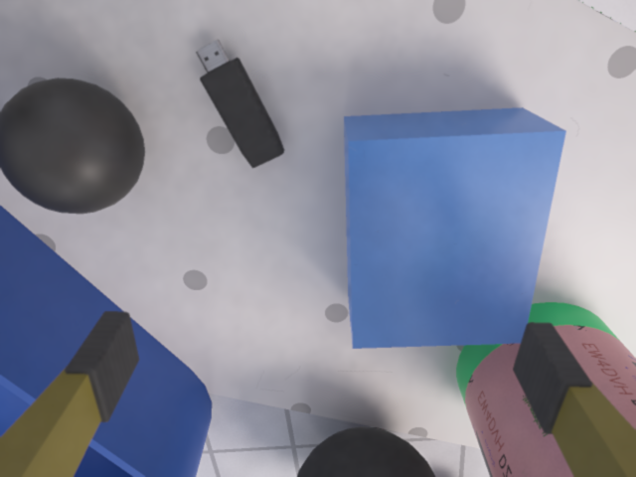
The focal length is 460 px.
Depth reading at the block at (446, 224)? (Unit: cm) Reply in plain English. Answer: Relative to the camera, the block at (446, 224) sits at a depth of 14cm.
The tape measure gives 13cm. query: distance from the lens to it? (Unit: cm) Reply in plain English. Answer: Seen from the camera, the block at (446, 224) lies at a depth of 13cm.
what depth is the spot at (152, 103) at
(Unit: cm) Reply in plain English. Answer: The distance between the lens and the spot at (152, 103) is 14cm.
